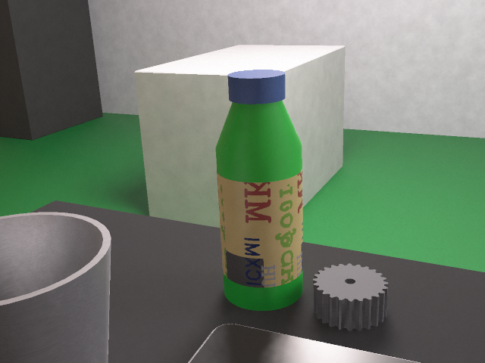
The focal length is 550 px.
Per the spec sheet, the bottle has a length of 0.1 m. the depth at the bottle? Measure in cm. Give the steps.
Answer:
Actual span = 10.0 cm (from the question)
Edges: (258, 69), (260, 310)
Span in pixels = √((260 - 258)² + (310 - 69)²) = 241 px
Depth = focal length × actual span / span in pixels = 550 × 10.0 / 241 = 22.8 cm
